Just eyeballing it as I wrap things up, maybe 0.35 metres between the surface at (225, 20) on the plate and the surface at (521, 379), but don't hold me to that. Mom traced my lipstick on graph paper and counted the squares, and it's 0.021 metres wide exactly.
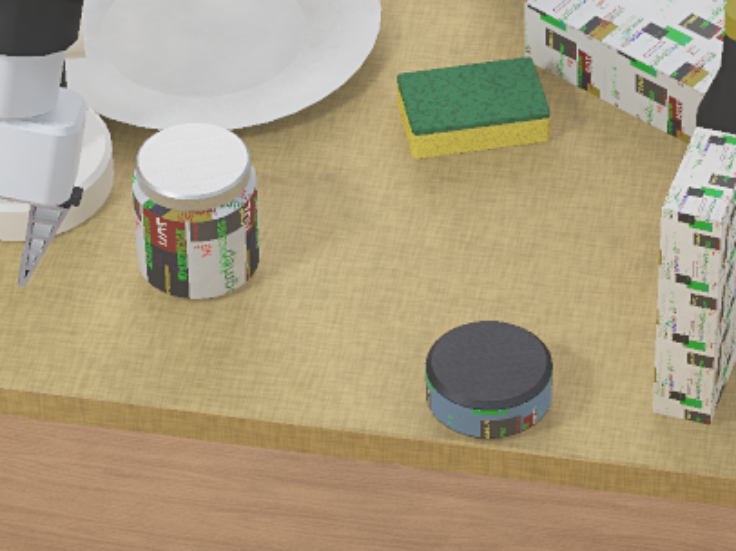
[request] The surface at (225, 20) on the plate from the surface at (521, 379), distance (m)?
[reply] 0.47
